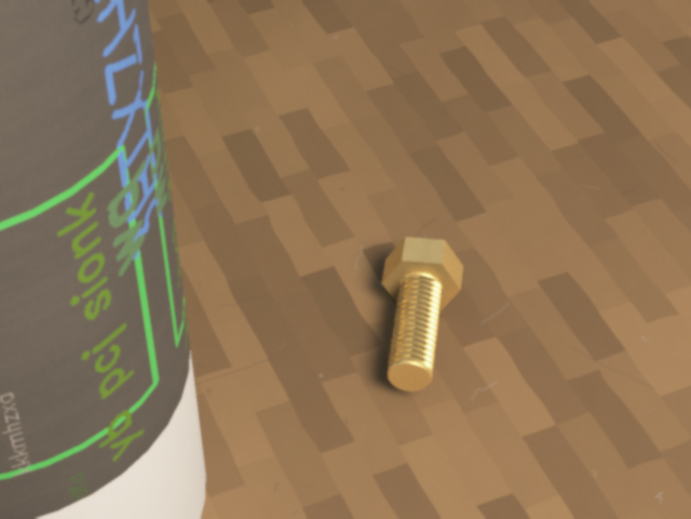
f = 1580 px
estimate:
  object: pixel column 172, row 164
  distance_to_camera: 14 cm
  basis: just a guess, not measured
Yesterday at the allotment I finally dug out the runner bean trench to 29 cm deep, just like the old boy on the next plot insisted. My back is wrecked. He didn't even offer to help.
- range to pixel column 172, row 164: 40 cm.
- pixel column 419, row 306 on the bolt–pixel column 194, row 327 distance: 5 cm.
